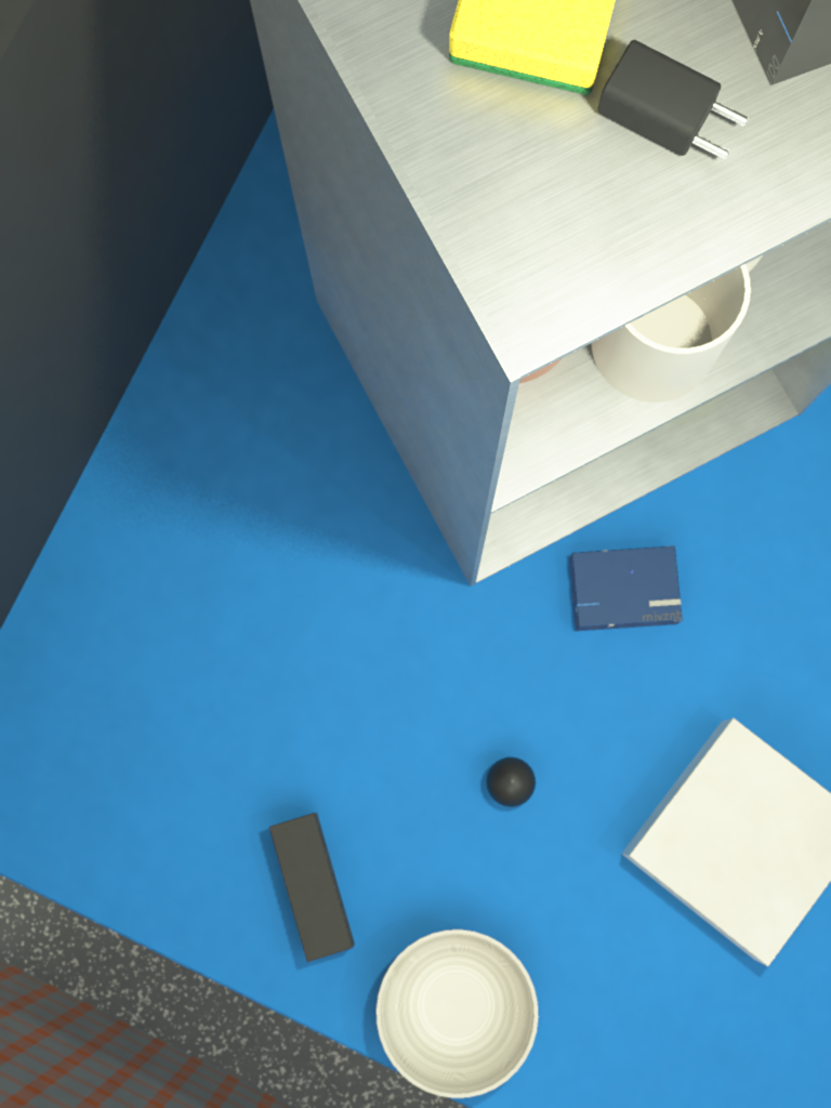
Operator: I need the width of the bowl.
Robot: about 13.2 centimetres
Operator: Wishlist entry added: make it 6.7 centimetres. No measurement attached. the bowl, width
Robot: about 13.2 centimetres
